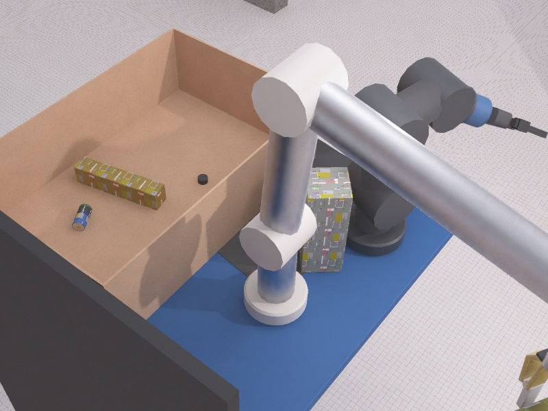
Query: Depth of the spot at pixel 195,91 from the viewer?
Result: 1634 mm
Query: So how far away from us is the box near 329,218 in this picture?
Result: 1191 mm
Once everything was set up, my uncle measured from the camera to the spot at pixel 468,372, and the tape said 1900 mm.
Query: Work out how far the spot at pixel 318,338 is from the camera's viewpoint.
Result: 1128 mm
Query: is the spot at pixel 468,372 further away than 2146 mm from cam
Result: no
